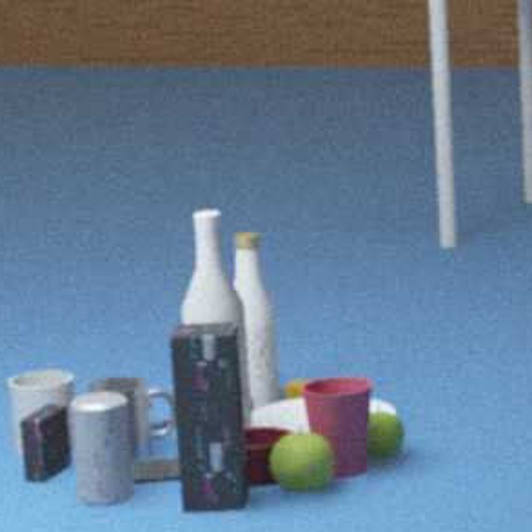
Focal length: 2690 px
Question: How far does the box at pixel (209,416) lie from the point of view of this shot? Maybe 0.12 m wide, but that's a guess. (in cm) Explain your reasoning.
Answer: Real size ≈ 7.5 cm
Endpoints: (176, 419), (242, 415)
Apparent size = √((242 − 176)² + (419 − 415)²) = 66 px
Distance = focal length × real size ÷ apparent size = 2690 × 7.5 ÷ 66 = 305.7 cm
